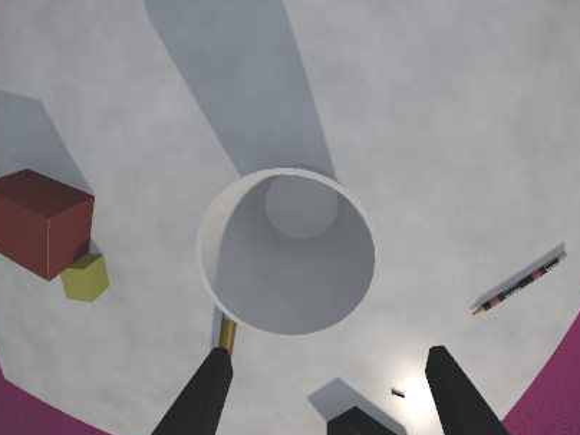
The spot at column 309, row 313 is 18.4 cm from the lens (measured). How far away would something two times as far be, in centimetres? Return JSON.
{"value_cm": 36.8}
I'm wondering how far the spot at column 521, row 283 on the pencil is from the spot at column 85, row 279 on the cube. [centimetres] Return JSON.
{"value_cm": 40.5}
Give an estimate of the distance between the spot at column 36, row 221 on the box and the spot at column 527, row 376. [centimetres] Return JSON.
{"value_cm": 52.5}
